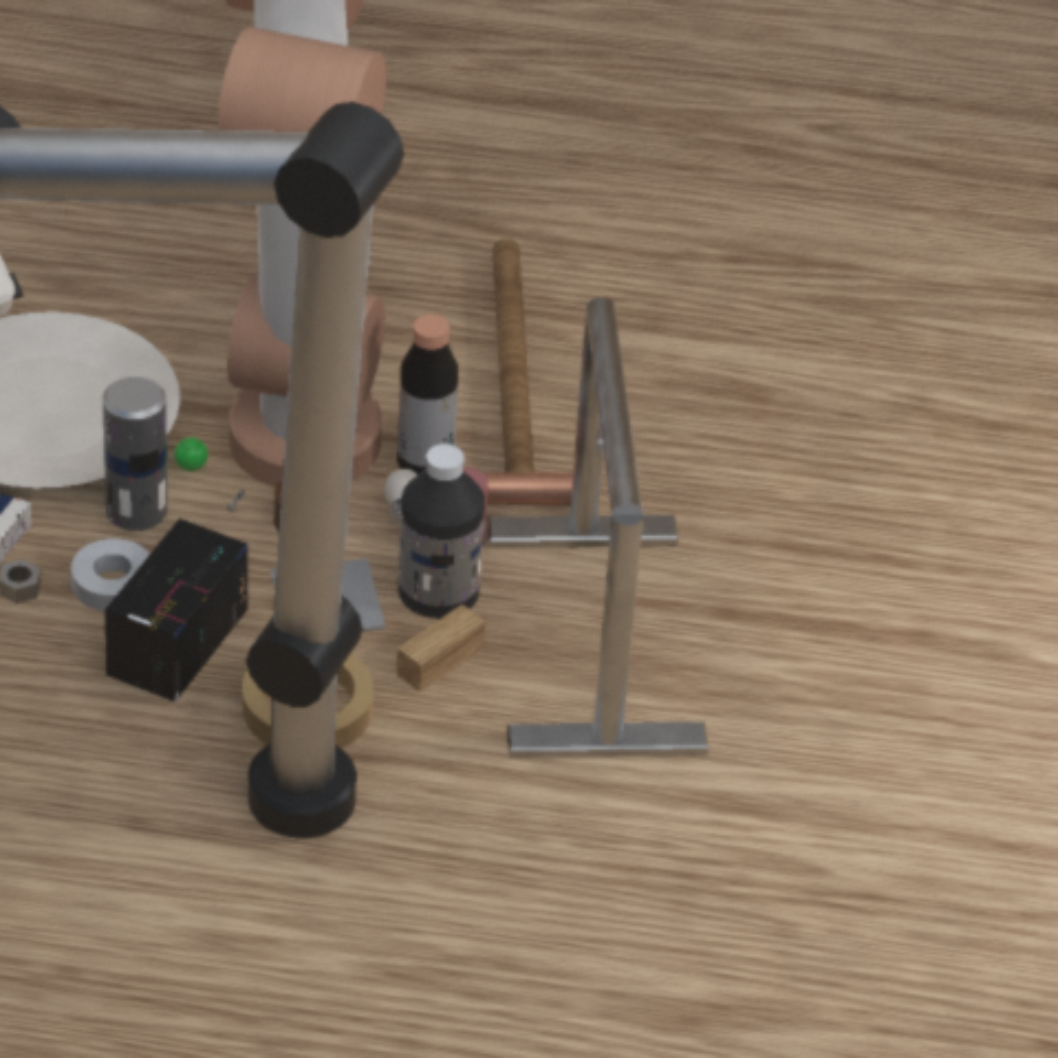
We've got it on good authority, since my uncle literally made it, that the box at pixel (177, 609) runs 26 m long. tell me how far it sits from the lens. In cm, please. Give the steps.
26 m can't be right, so I'll go by the picture.
Actual size ≈ 14.8 cm
Opposite edges: (120, 680), (231, 538)
Size in the image = √((231 − 120)² + (680 − 538)²) = 180 px
Focal length ≈ 4050 px
Distance = focal length × actual size ÷ size in the image = 4050 × 14.8 ÷ 180 = 333.0 cm
